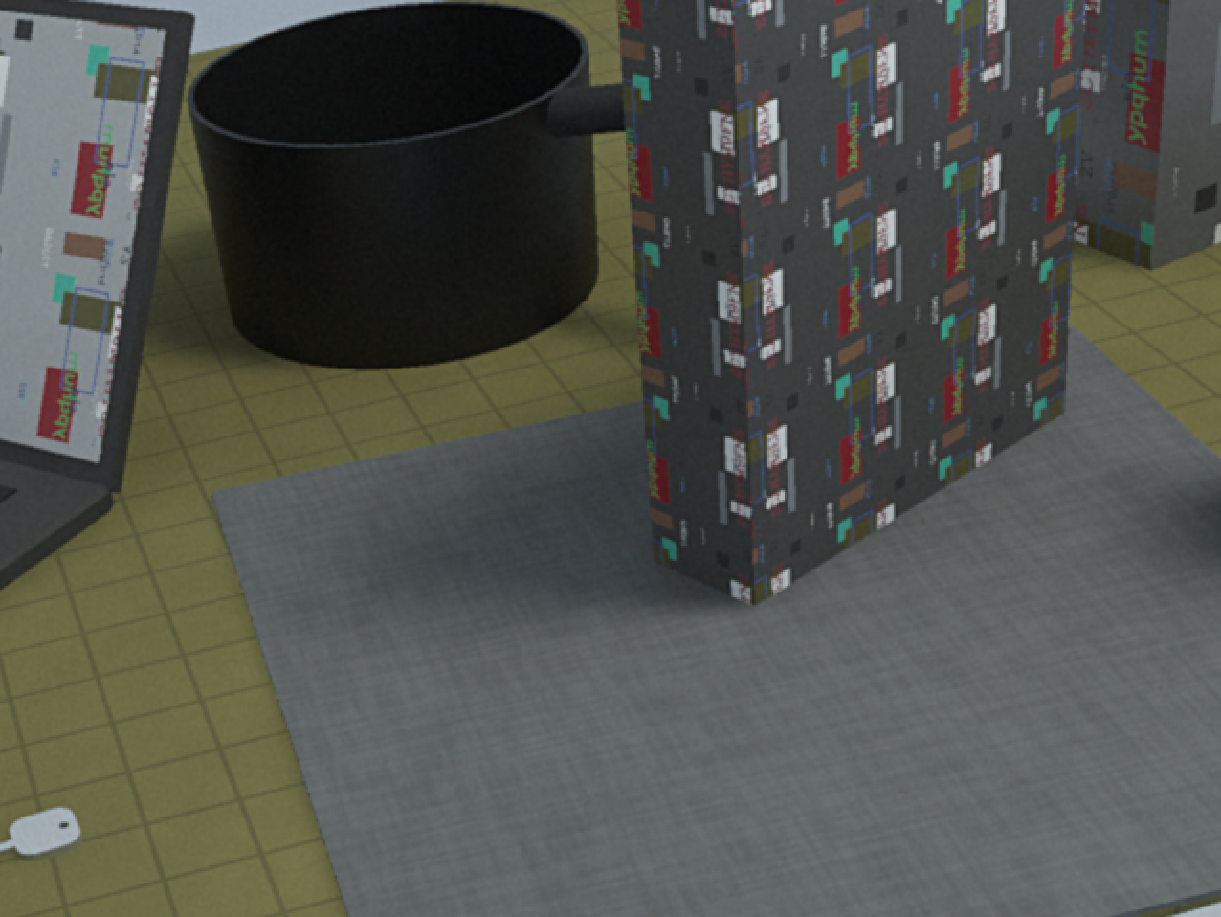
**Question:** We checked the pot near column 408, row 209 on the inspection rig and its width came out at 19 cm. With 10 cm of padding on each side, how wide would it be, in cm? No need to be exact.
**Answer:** 39

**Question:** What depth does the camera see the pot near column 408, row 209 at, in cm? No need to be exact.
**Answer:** 111

